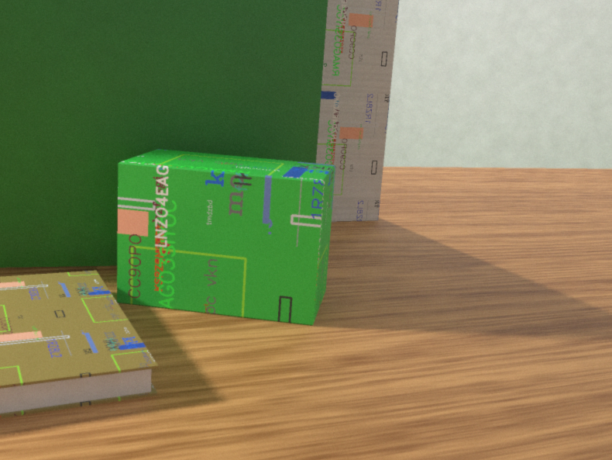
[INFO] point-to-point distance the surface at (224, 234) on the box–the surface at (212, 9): 12.9 cm.
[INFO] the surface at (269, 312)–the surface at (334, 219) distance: 22.3 cm.
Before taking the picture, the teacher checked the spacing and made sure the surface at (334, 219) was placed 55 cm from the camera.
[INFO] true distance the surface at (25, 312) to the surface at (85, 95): 12.8 cm.
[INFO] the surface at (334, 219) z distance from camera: 55 cm.
